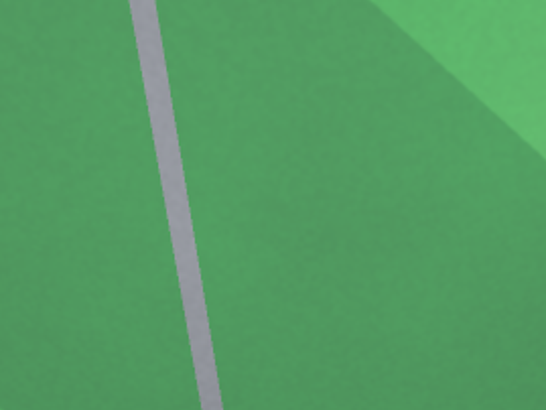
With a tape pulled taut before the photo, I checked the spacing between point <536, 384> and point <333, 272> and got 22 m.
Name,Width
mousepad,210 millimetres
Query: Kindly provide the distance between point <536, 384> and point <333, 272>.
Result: About 22 millimetres, going by the photo. Is 22 m a typo?
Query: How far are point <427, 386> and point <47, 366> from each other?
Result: 35 millimetres
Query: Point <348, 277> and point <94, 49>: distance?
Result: 29 millimetres
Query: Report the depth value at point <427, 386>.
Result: 92 millimetres
